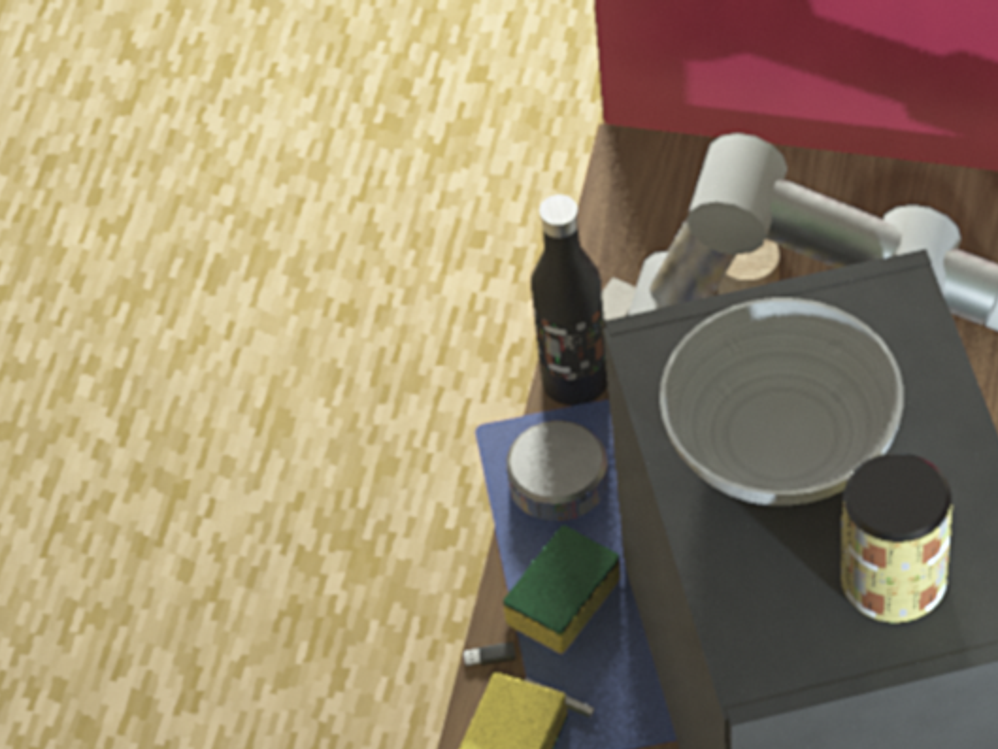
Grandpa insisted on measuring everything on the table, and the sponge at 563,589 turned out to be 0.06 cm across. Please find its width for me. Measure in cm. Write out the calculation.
0.06 cm can't be right, so I'll go by the picture.
Distance from the camera ≈ 253.5 cm
Edges: (532, 565), (593, 612)
Span in pixels = √((593 − 532)² + (612 − 565)²) = 77 px
Focal length ≈ 3090 px
True span = distance from the camera × span in pixels / focal length = 253.5 × 77 / 3090 = 6.3 cm
